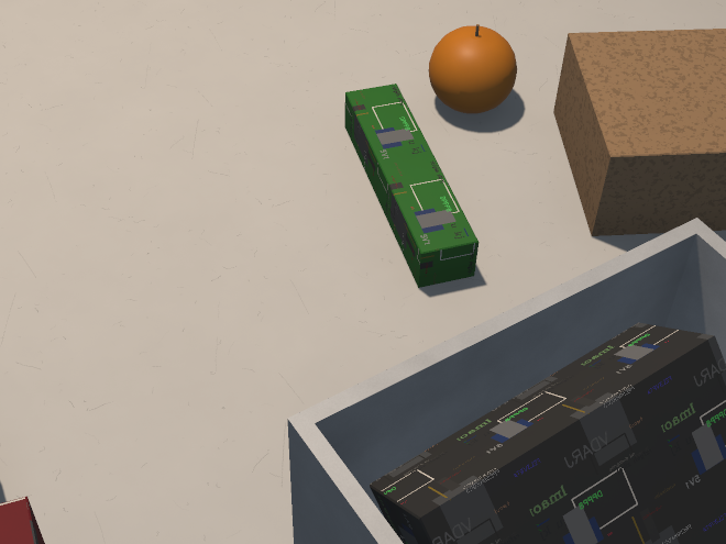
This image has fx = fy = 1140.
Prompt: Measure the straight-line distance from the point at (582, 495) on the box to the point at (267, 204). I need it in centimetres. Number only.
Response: 43.5

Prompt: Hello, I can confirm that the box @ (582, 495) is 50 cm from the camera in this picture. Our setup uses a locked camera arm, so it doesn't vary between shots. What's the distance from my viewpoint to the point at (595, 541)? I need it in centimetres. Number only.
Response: 50.4

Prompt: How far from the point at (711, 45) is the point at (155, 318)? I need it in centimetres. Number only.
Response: 47.4

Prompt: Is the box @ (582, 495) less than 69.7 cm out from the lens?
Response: yes

